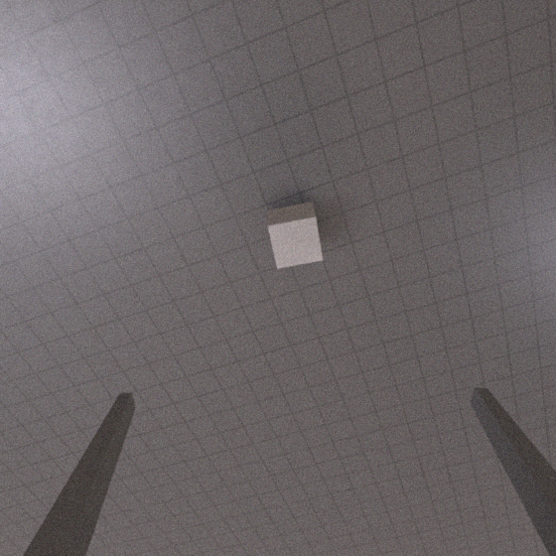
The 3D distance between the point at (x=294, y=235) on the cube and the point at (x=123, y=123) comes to 110 millimetres.
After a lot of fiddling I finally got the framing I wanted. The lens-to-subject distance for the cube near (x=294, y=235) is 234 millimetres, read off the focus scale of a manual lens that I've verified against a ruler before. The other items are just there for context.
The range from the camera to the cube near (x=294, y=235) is 234 millimetres.
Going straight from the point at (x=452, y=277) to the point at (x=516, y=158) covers 79 millimetres.
